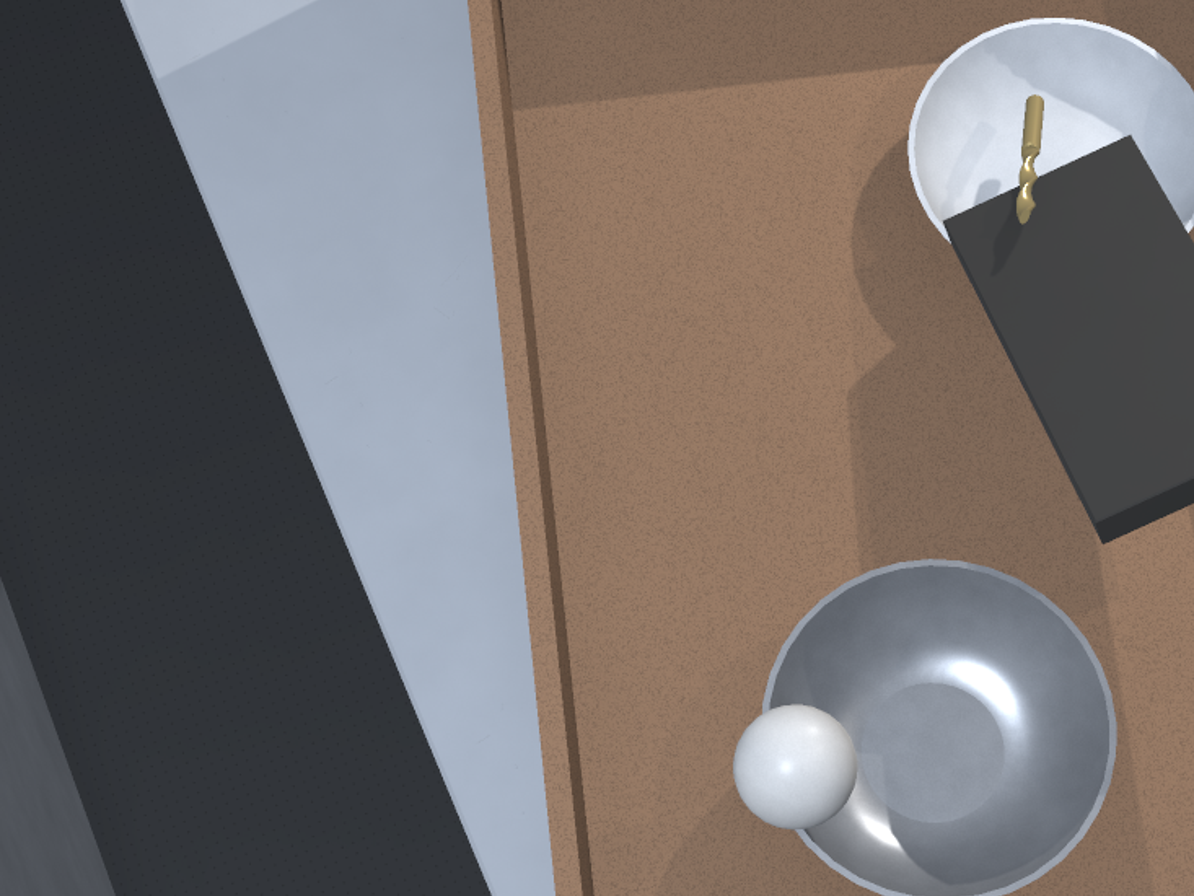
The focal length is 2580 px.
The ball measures 2 inches across.
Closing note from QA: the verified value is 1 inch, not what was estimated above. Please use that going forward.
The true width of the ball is 1 inch.
